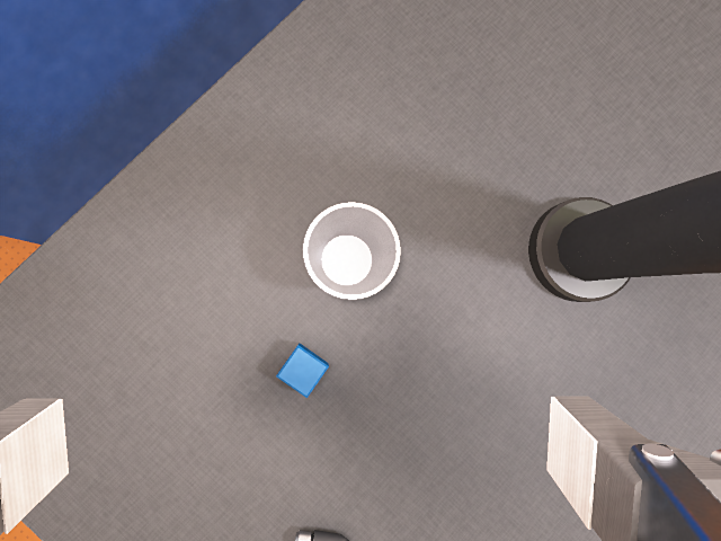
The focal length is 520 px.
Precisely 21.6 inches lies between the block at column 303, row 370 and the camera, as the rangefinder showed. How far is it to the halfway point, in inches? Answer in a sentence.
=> It works out to 10.8 inches.
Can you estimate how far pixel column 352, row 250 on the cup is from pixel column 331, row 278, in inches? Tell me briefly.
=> 1.6 inches
